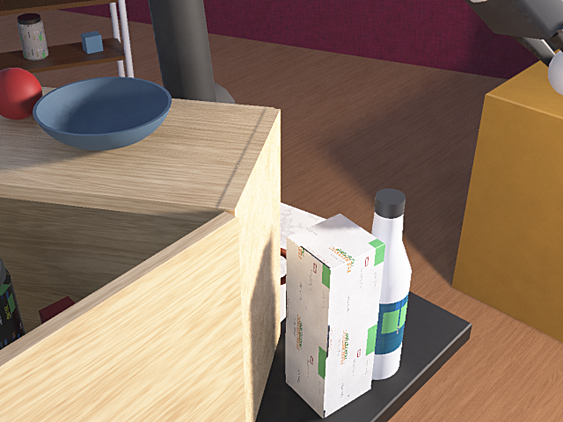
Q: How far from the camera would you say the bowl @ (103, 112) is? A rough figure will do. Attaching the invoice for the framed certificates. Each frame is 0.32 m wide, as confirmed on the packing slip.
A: 0.7 m
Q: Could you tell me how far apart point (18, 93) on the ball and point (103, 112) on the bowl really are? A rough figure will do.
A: 0.08 m
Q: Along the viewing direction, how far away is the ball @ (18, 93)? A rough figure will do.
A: 0.67 m
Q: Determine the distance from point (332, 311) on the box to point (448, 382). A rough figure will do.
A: 1.29 m
